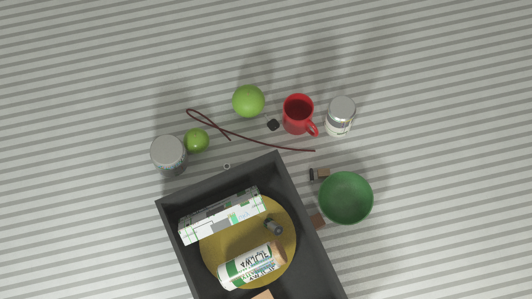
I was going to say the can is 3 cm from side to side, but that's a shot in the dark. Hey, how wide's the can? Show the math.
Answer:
Distance ≈ 157.9 cm
Edges: (326, 112), (352, 120)
Span in the image = √((352 − 326)² + (120 − 112)²) = 27 px
Focal length ≈ 680 px
Actual span = distance × span in the image / focal length = 157.9 × 27 / 680 = 6.3 cm
